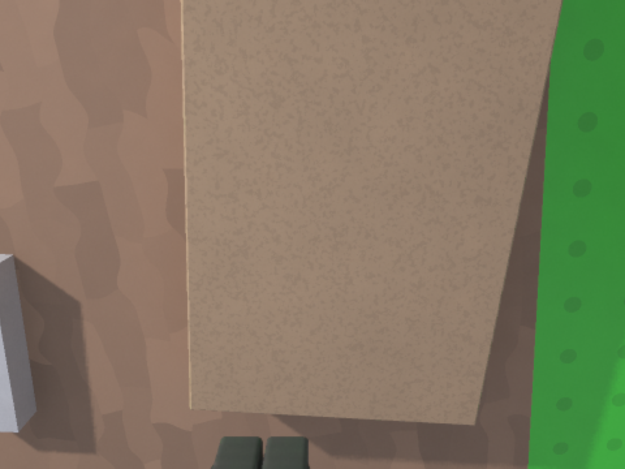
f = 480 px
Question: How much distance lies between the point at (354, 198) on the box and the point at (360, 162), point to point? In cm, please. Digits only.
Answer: 1.1

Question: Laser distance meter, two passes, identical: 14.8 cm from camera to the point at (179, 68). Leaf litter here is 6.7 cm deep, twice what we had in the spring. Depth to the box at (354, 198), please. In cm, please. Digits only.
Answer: 13.5

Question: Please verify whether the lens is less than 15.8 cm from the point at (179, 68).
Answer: yes

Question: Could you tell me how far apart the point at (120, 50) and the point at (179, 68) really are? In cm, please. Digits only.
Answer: 1.8

